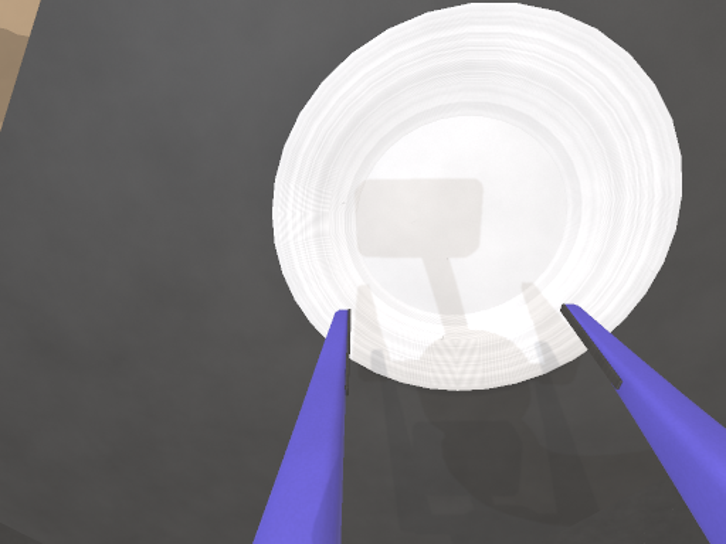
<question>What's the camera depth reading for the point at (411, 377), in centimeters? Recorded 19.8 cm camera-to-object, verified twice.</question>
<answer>19.8 cm</answer>
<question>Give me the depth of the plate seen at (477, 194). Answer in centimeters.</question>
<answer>17.2 cm</answer>
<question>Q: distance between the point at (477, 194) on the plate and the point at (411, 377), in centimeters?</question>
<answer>9.9 cm</answer>
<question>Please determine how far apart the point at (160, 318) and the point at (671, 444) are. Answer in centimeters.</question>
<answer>23.5 cm</answer>
